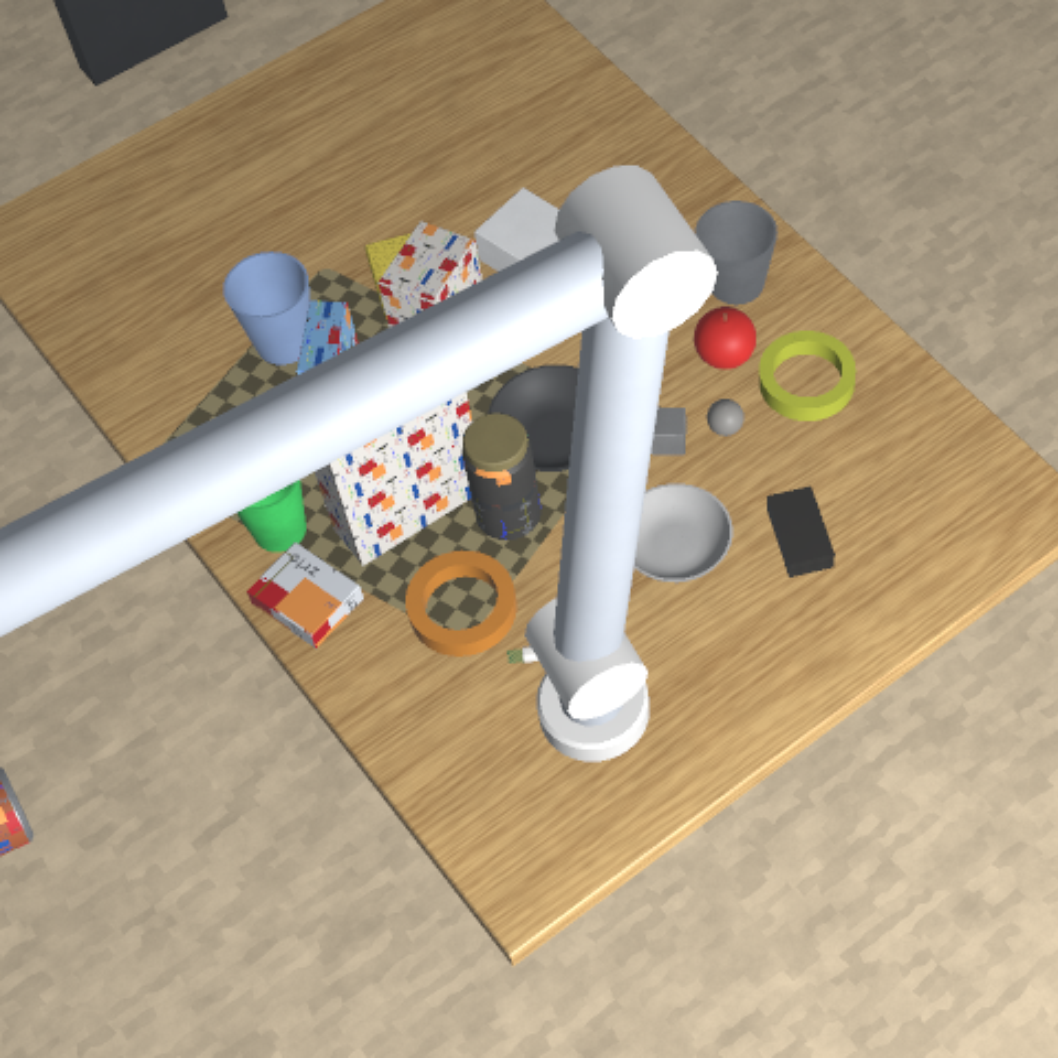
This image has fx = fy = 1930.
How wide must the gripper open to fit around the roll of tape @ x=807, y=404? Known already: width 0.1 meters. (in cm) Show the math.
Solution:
Actual size = 10.0 cm (from the question)
There's nothing to calculate: the width is 10.0 cm.
